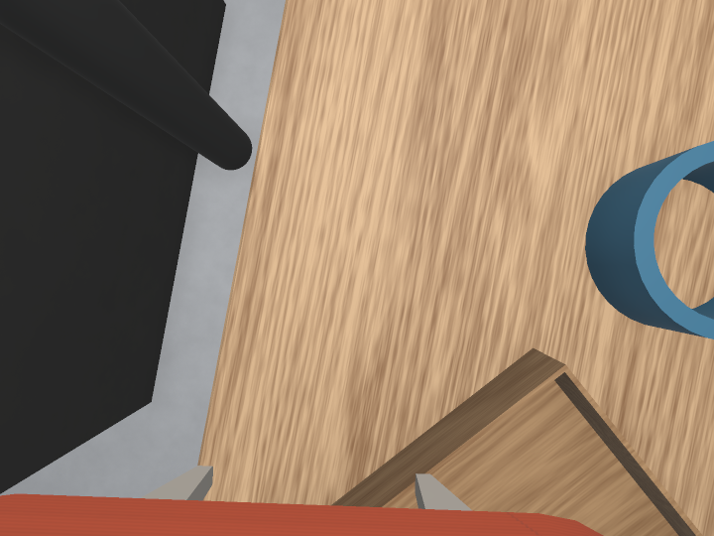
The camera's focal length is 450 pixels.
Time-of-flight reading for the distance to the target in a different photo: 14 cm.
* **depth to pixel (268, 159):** 26.3 cm.
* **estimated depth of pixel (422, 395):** 26 cm.
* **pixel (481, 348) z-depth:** 25.9 cm.
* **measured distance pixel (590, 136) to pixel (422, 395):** 17.6 cm.
